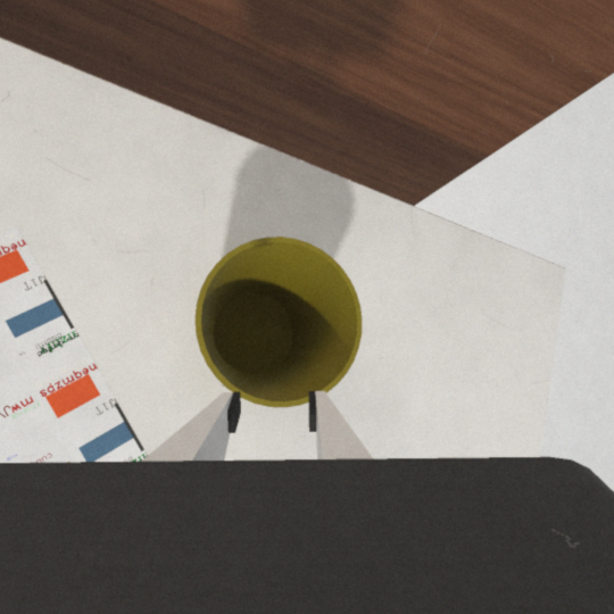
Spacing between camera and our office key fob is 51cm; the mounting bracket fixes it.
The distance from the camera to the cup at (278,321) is 31.8cm.
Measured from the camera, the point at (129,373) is 28.9cm away.
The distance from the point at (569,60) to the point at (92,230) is 47.4cm.
